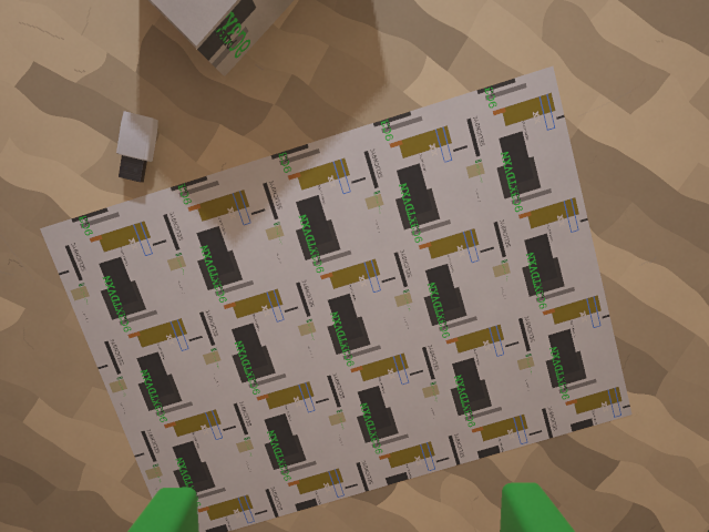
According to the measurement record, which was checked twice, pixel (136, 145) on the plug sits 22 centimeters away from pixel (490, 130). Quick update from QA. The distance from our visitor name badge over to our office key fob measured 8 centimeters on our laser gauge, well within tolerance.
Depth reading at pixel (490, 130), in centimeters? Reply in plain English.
The depth is 28 centimeters.

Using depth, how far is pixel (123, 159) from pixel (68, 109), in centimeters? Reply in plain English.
Straight line: 4.8 centimeters.

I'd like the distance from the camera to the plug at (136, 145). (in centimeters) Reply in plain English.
Depth: 27 centimeters.

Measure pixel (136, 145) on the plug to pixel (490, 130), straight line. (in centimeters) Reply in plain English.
It's 22 centimeters, as stated.

